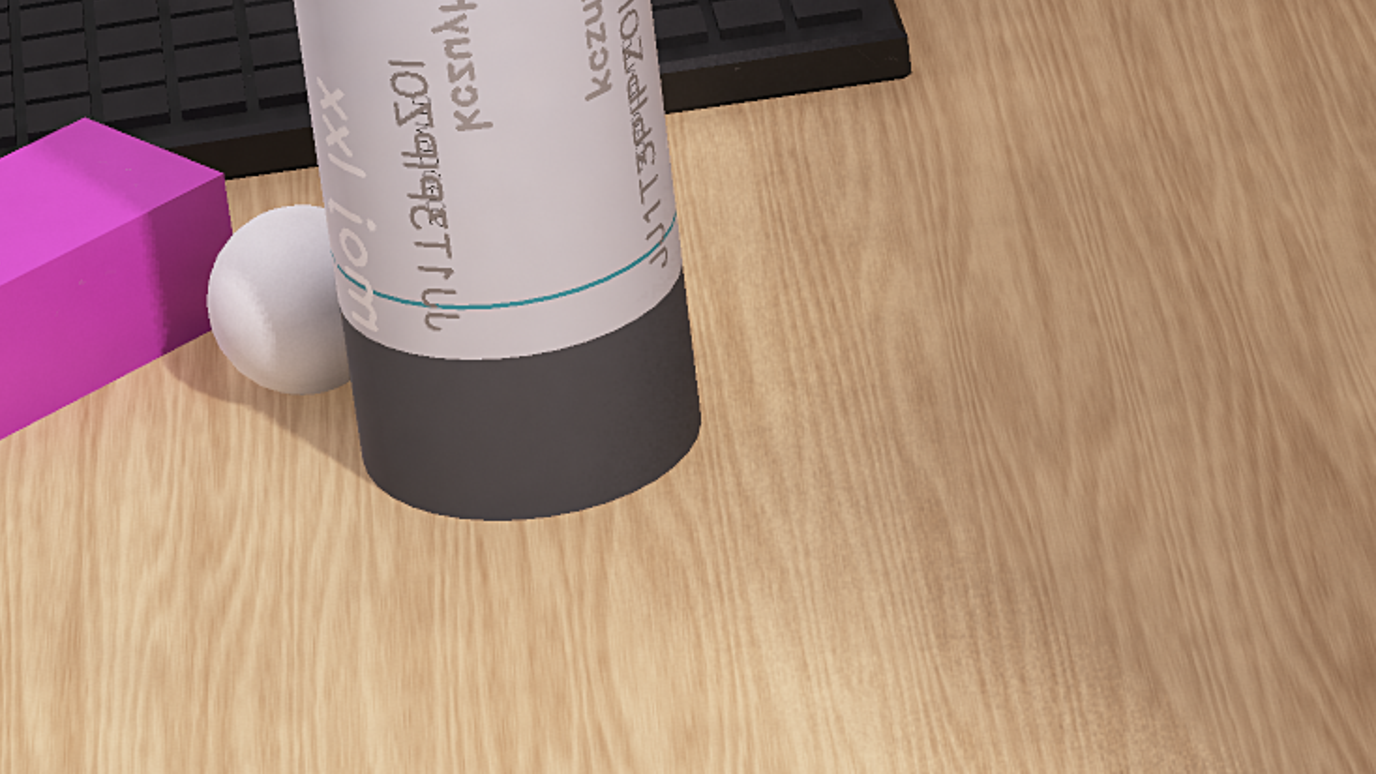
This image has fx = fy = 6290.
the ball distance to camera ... 1.4 metres
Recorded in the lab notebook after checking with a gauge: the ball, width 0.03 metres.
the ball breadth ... 0.03 metres
